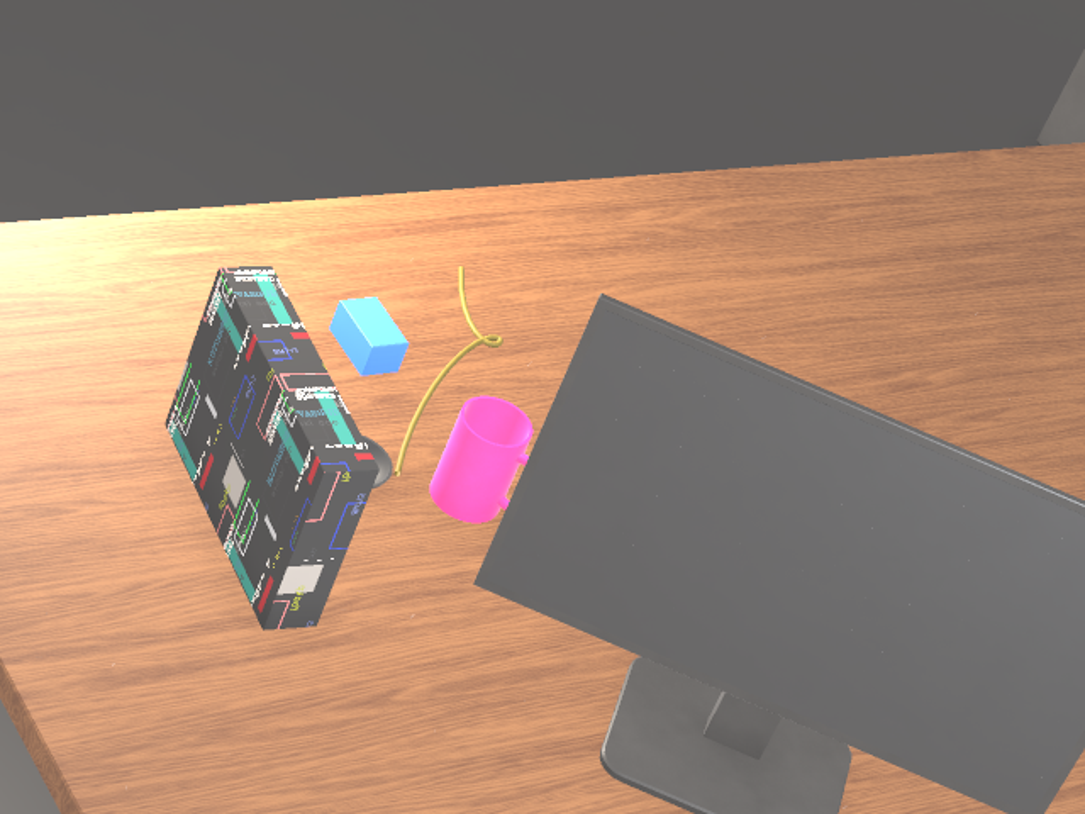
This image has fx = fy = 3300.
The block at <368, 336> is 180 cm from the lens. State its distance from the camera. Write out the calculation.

Depth ~ 180.0 cm (from the question)
There's nothing to calculate: the depth is 180.0 cm.
